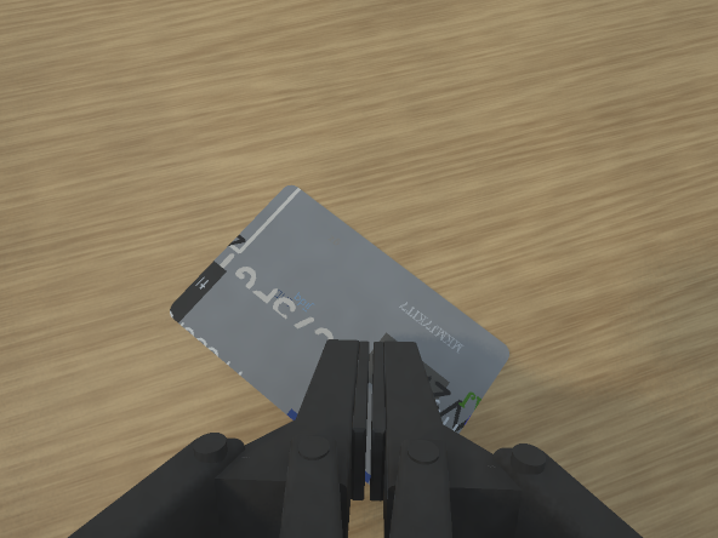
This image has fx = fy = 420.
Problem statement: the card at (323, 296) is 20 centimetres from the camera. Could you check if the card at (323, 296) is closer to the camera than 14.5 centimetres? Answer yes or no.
No

